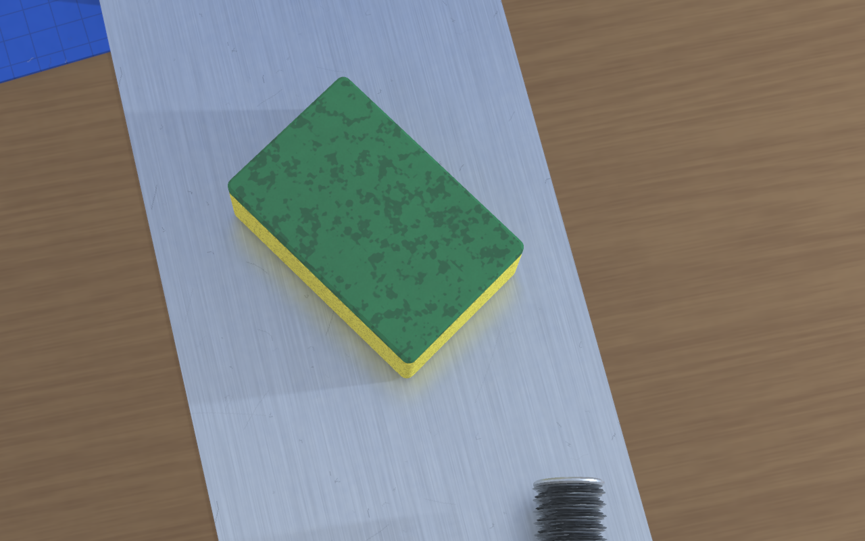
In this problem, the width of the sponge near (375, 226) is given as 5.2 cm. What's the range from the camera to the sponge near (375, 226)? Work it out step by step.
True size = 5.2 cm (your figure)
Endpoints: (312, 288), (435, 161)
Size in pixels = sqrt((435 - 312)^2 + (288 - 161)^2) = 177 px
Focal length ≈ 1690 px
Depth = focal length * true size / size in pixels = 1690 * 5.2 / 177 = 49.6 cm
